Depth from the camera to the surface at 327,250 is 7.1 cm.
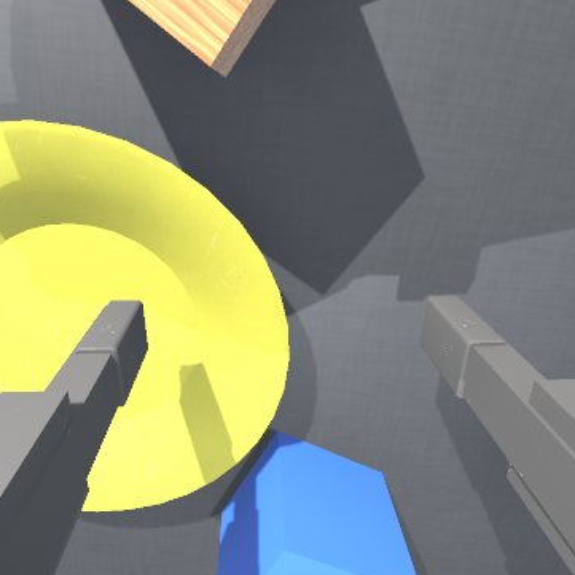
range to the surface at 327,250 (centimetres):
7.1
